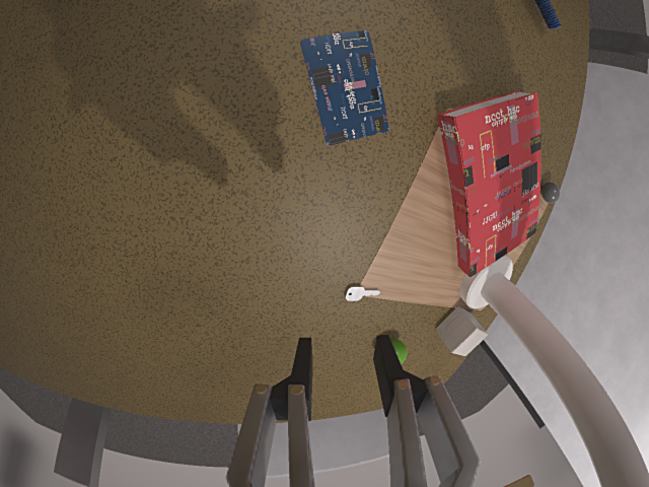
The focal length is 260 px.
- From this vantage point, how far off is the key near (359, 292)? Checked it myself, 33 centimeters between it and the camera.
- 33 centimeters
